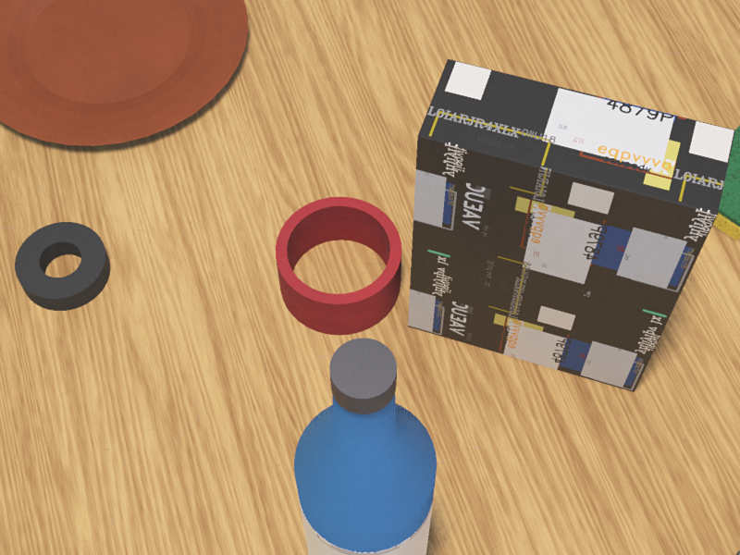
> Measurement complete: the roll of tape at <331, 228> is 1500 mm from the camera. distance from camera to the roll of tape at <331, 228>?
The depth is 1500 mm.
